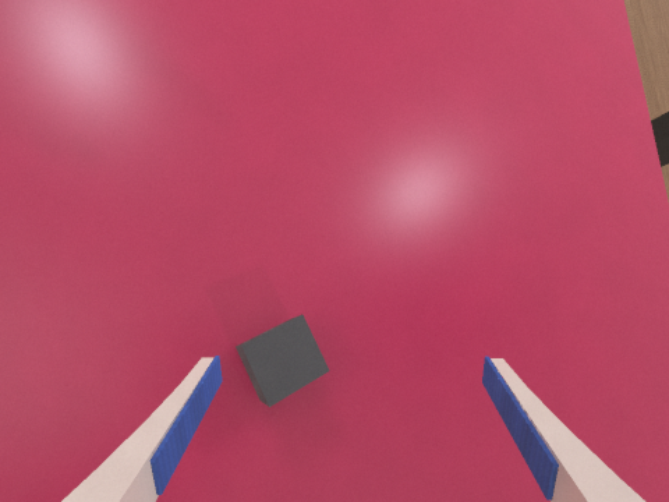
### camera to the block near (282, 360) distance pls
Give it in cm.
18.4

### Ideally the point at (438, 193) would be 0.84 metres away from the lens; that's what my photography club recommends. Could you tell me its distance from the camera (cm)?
28.3

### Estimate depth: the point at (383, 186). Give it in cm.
26.7

